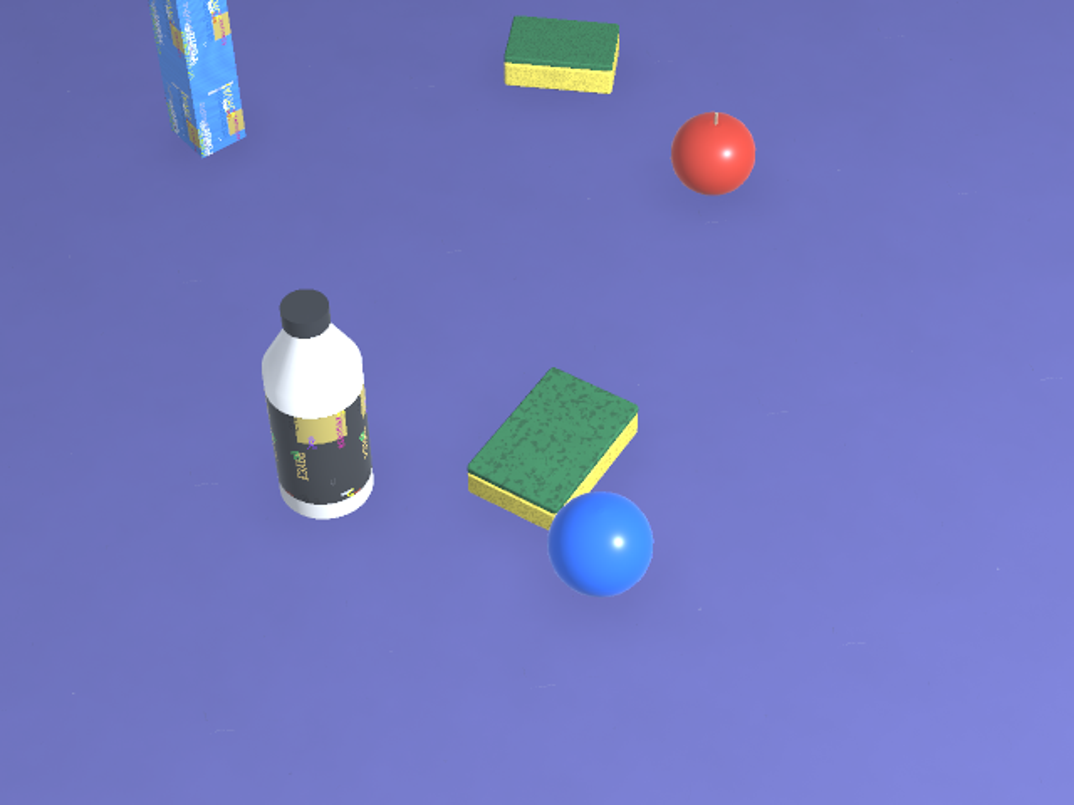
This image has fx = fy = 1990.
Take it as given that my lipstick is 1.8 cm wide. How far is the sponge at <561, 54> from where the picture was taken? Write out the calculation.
Actual span ≈ 8.9 cm
Endpoints: (506, 50), (616, 59)
Span in the image = √((616 - 506)² + (59 - 50)²) = 110 px
Depth = focal length × actual span / span in the image = 1990 × 8.9 / 110 = 161.0 cm
